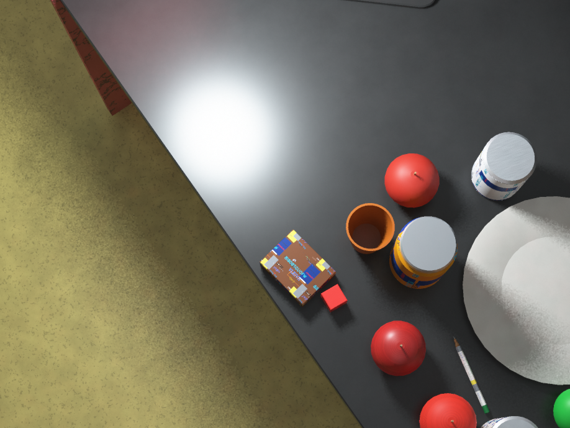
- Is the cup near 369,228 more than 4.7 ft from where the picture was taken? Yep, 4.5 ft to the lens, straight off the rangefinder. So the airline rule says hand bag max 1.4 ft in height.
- No.
